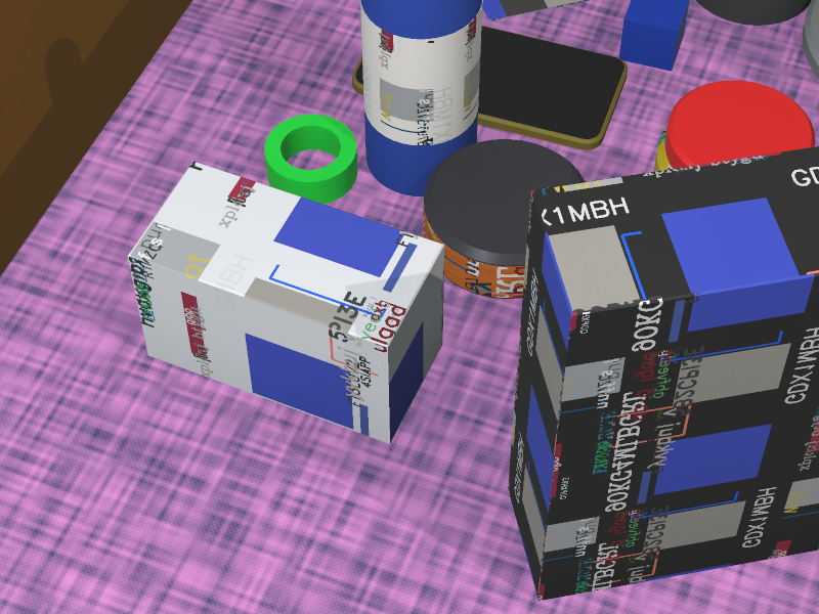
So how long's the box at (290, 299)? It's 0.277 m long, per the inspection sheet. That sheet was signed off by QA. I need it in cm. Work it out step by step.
Physical size = 27.7 cm (your figure)
There's nothing to calculate: the length is 27.7 cm.
